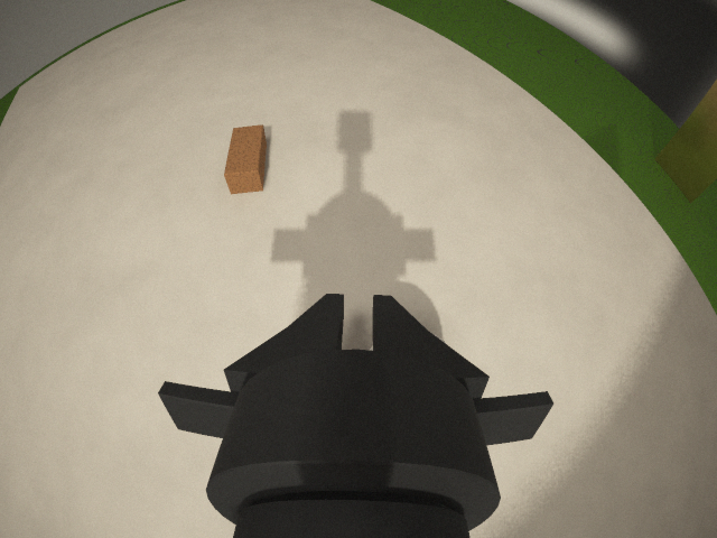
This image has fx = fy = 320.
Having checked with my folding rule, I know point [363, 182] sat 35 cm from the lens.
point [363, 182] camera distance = 35 cm.
